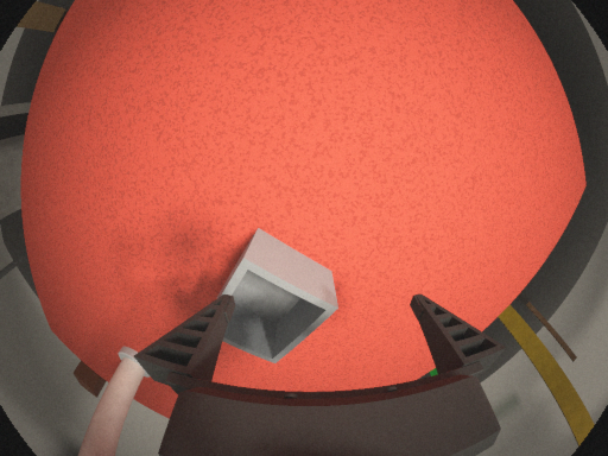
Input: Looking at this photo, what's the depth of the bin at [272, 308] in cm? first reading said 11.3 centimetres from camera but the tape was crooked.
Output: 23.5 centimetres
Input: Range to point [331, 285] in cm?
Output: 19.2 centimetres
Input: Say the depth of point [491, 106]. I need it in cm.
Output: 14.5 centimetres
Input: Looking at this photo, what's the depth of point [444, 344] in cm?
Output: 8.1 centimetres
